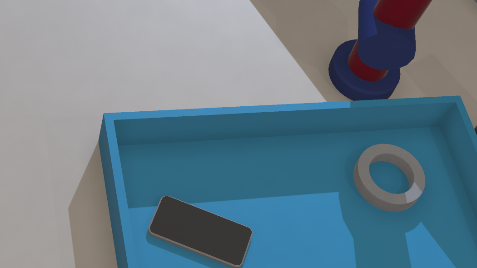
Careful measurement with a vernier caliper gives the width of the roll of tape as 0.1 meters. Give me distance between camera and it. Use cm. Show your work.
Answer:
Actual span ≈ 10.0 cm (as stated)
Endpoints: (359, 158), (418, 197)
Apparent span = √((418 - 359)² + (197 - 158)²) = 71 px
Focal length ≈ 970 px
Distance = focal length · actual span / apparent span = 970 · 10.0 / 71 = 136.6 cm
